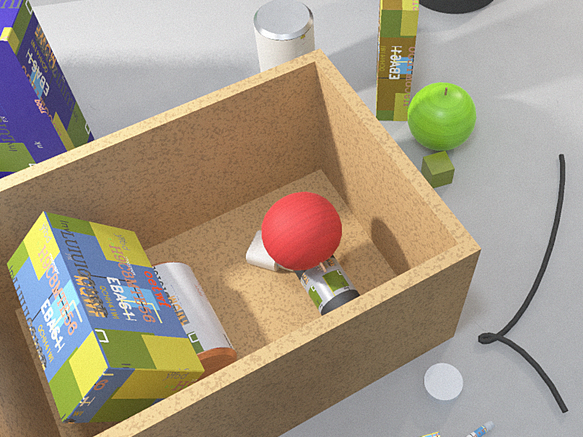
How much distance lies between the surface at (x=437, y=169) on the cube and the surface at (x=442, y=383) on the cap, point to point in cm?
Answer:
24.1
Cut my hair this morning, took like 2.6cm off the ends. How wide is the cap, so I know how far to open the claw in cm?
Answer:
3.6
